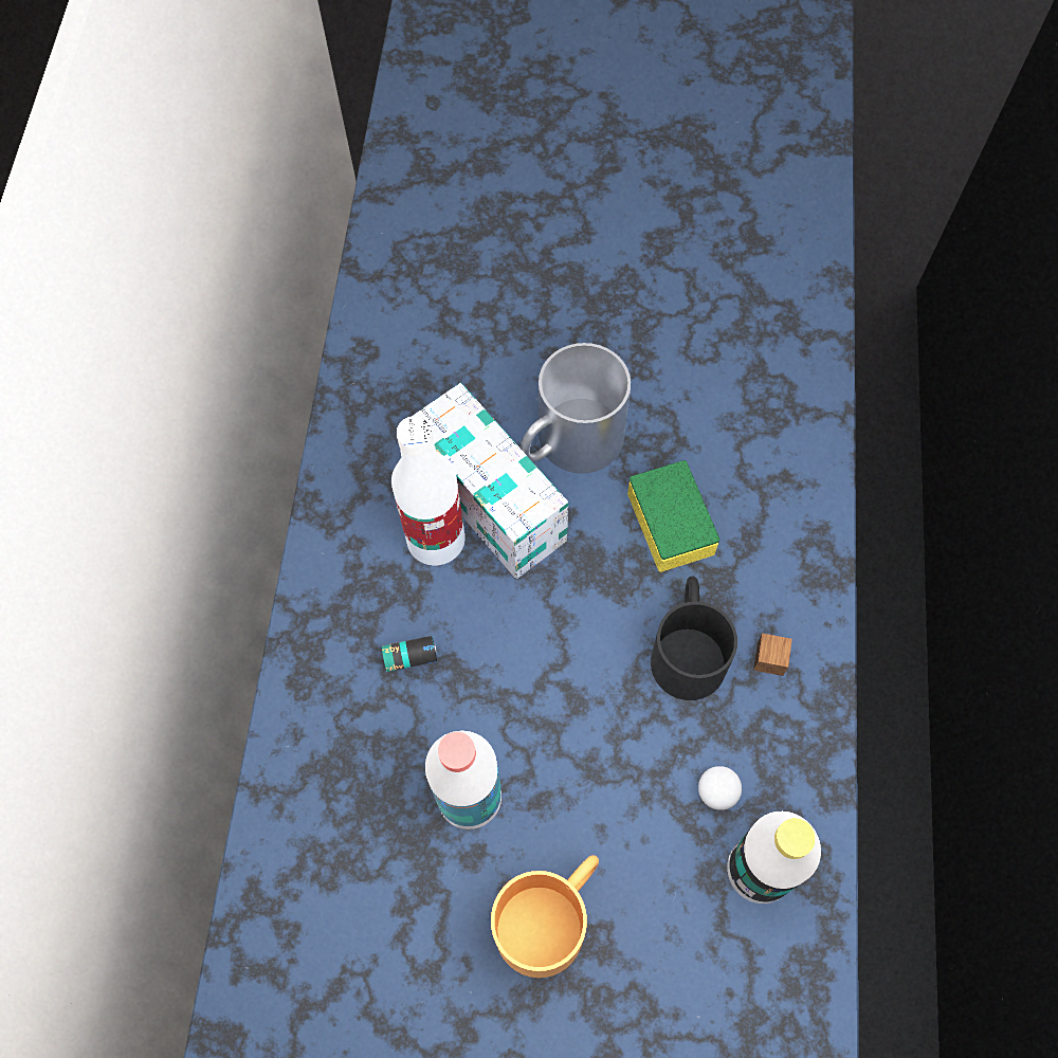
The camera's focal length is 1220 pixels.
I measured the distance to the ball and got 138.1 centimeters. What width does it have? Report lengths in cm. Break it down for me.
Depth = 138.1 cm (from the question)
Edges: (698, 788), (741, 788)
Apparent size = 741 − 698 = 43 px
Physical size = depth × apparent size ÷ focal length = 138.1 × 43 ÷ 1220 = 4.9 cm
